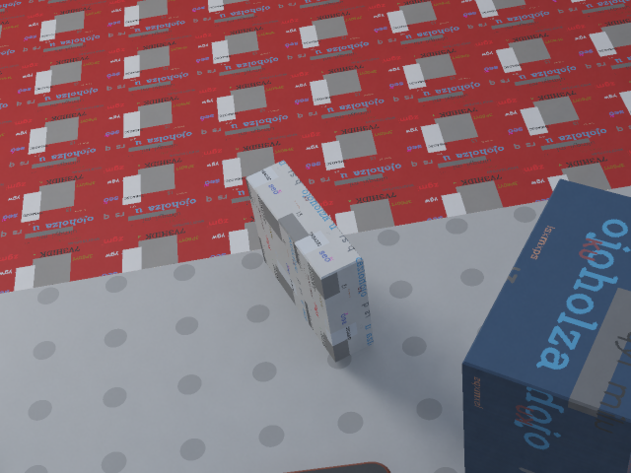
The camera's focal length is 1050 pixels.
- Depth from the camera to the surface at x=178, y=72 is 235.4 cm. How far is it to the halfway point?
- 117.7 cm.
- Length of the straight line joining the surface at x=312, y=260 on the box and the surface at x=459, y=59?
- About 178.3 cm.
